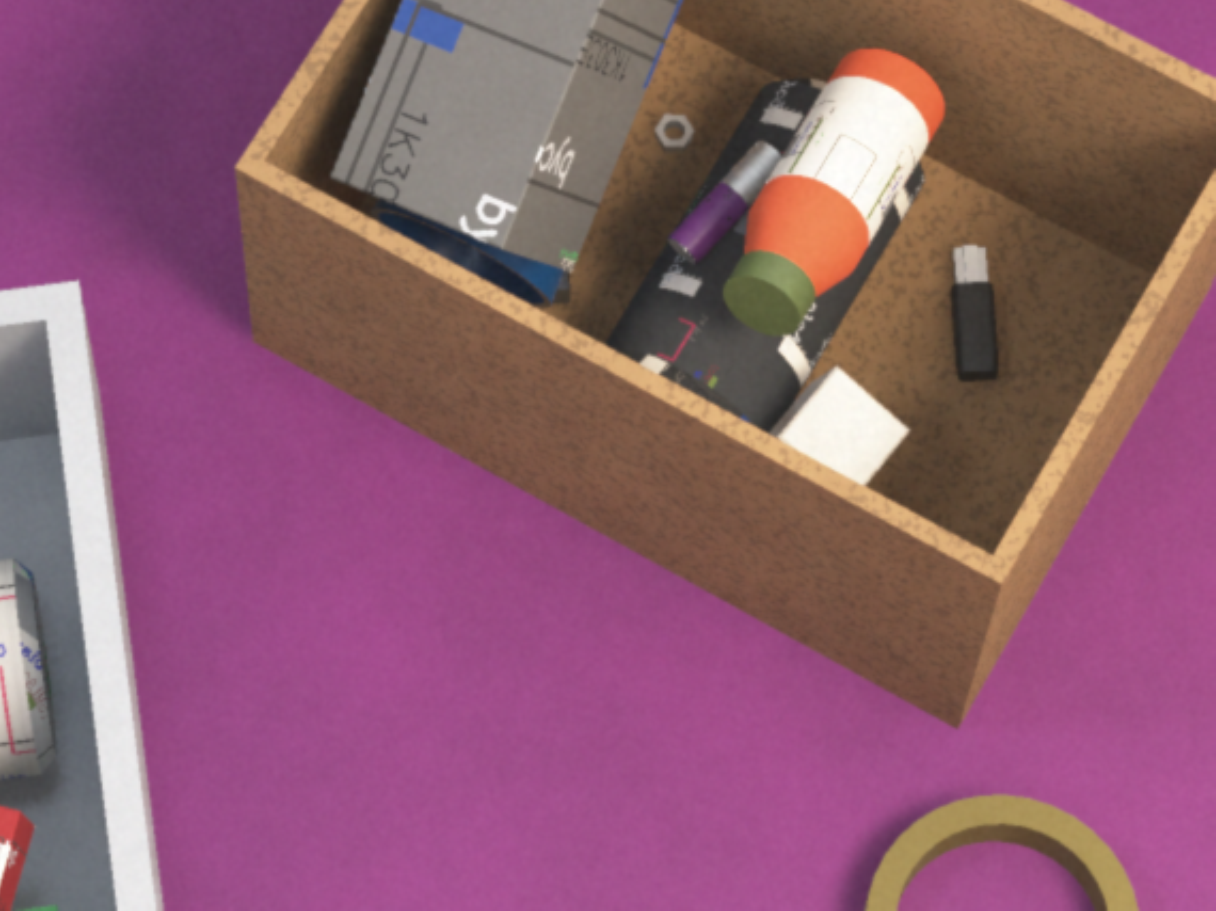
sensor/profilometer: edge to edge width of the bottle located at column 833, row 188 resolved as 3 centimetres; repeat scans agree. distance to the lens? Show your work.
Actual size ~ 3.0 cm (from the question)
Edges: (779, 164), (880, 224)
Size in pixels = sqrt((880 - 779)**2 + (224 - 164)**2) = 117 px
Focal length ~ 5290 px
Distance = focal length * actual size / size in pixels = 5290 * 3.0 / 117 = 135.6 cm
